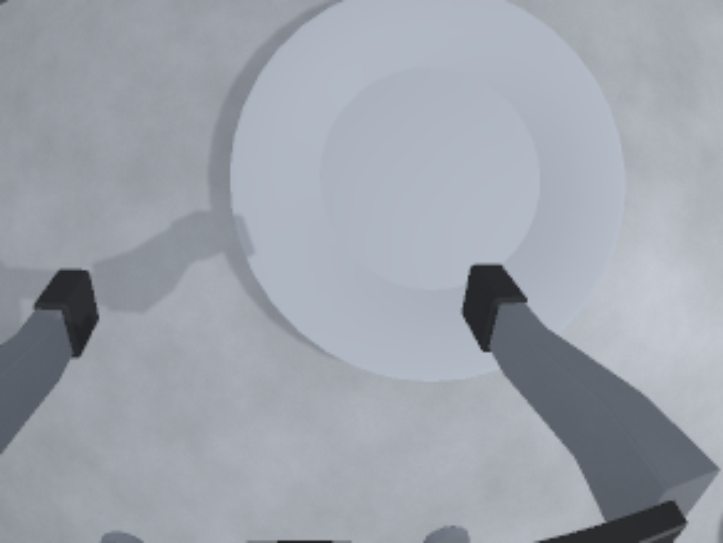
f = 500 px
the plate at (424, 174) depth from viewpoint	24.6 cm
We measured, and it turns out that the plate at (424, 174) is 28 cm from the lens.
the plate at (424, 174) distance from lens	28 cm
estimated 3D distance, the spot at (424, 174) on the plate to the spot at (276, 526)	23.9 cm
